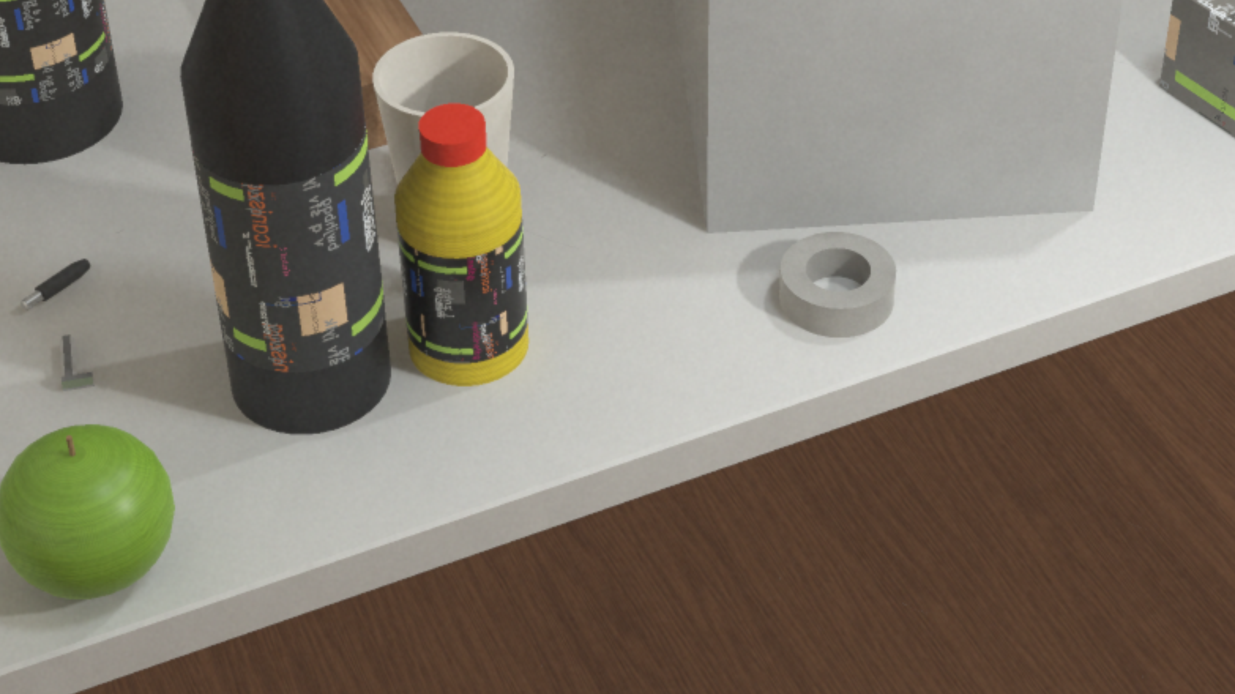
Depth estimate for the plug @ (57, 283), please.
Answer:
roughly 46.6 inches
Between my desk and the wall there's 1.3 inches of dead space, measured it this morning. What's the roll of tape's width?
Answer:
roughly 2.2 inches
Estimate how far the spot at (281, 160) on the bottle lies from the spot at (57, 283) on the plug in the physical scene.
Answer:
roughly 9.1 inches
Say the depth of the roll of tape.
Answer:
roughly 45.2 inches
